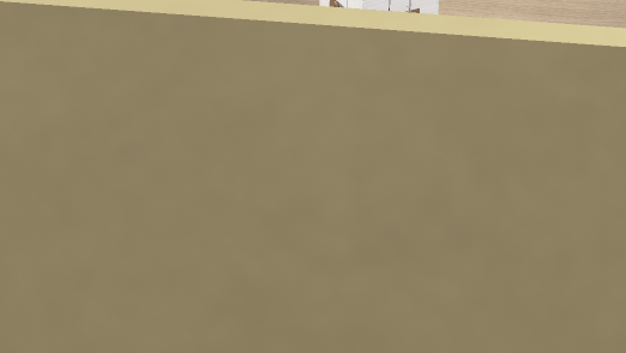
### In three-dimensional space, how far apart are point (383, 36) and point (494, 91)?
I'd say 0.07 meters.

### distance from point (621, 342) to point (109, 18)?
Just about 0.33 meters.

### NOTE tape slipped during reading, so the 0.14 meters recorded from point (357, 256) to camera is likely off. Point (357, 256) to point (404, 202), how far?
They're about 0.04 meters apart.

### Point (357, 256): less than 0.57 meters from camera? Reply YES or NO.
NO.

